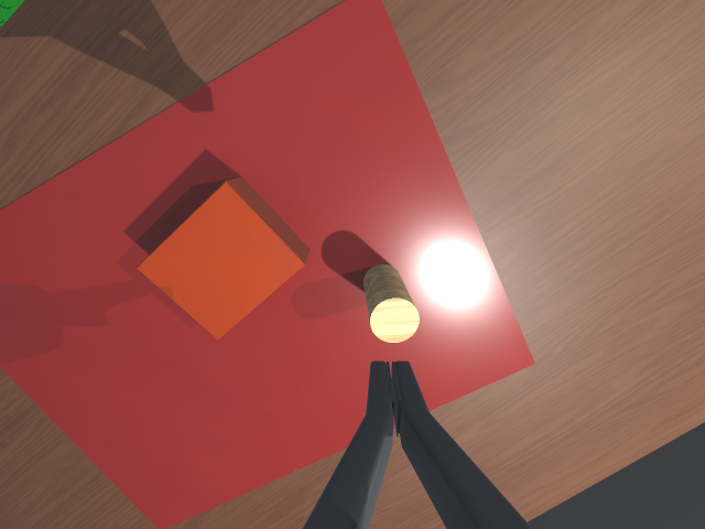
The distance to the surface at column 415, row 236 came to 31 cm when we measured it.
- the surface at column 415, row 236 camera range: 31 cm
